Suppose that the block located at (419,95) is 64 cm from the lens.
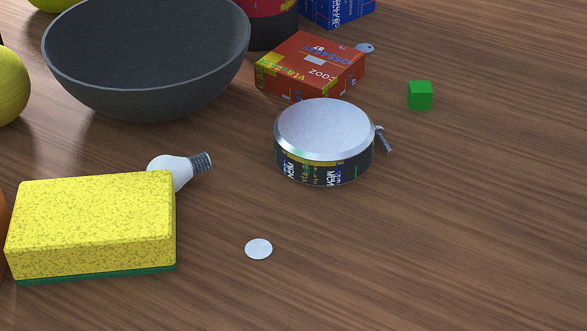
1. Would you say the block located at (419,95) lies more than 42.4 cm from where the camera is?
yes
